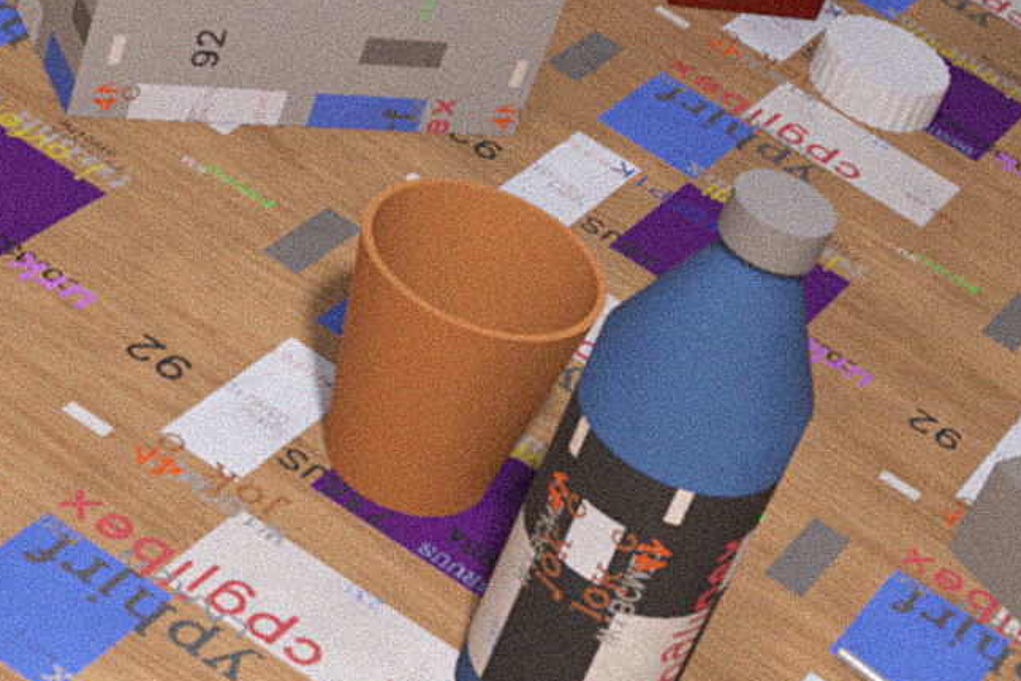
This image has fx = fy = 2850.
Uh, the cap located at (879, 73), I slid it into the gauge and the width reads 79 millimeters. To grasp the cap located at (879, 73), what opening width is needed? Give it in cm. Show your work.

Physical span ≈ 7.9 cm (from the question)
No estimate is needed, so the answer is 7.9 cm.
